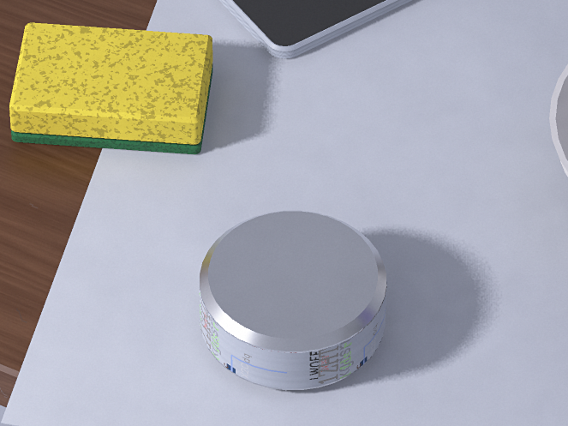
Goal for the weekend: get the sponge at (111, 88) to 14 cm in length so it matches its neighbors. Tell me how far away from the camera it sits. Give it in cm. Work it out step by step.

Physical size ≈ 9.3 cm
Endpoints: (14, 81), (208, 95)
Apparent size = √((208 − 14)² + (95 − 81)²) = 195 px
Focal length ≈ 3870 px
Distance = focal length × physical size ÷ apparent size = 3870 × 9.3 ÷ 195 = 184.6 cm
